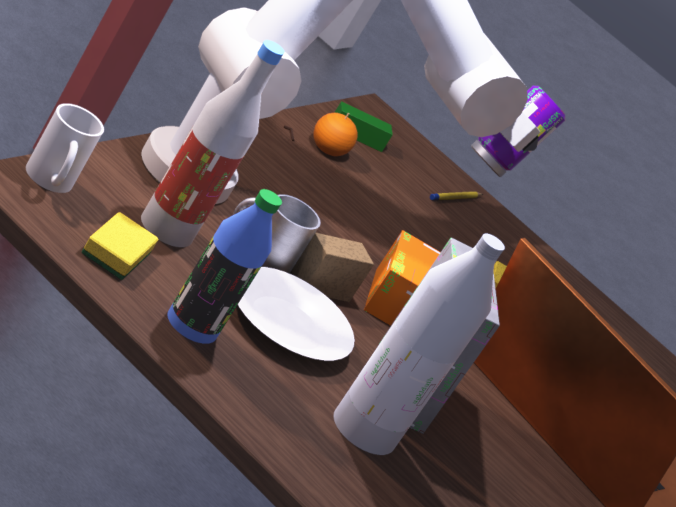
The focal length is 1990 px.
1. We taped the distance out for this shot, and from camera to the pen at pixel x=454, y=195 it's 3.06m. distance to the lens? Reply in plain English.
The camera is separated from the pen at pixel x=454, y=195 by 3.06m.
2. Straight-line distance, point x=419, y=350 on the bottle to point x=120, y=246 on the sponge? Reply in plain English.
The direct distance between point x=419, y=350 on the bottle and point x=120, y=246 on the sponge works out to 0.39m.
